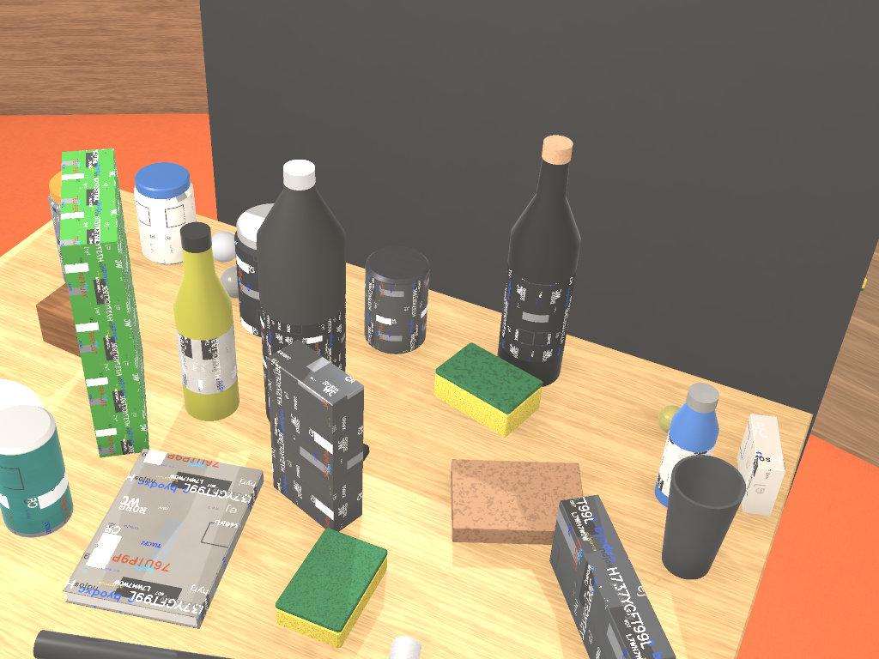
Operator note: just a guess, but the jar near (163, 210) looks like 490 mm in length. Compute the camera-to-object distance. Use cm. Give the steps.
True size ~ 12.8 cm
Endpoints: (159, 162), (173, 263)
Size in pixels = sqrt((173 - 159)**2 + (263 - 162)**2) = 102 px
Focal length ~ 1150 px
Depth = focal length * true size / size in pixels = 1150 * 12.8 / 102 = 144.3 cm
